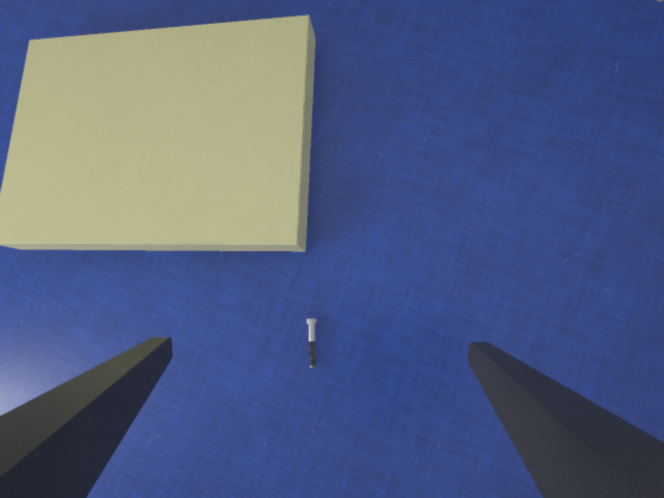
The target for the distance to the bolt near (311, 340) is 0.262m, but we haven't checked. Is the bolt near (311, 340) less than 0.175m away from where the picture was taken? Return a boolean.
False
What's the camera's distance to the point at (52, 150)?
0.317m
